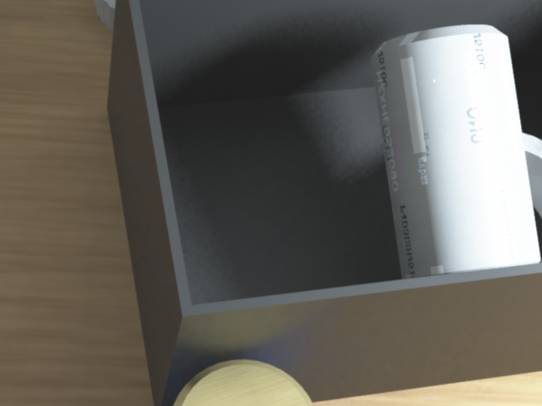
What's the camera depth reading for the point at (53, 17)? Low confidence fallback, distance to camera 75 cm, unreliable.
Approximately 94 cm.
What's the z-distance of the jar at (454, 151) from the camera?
I'd estimate 78.1 cm.
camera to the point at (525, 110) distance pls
95.5 cm.
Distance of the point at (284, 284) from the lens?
Approximately 88.2 cm.
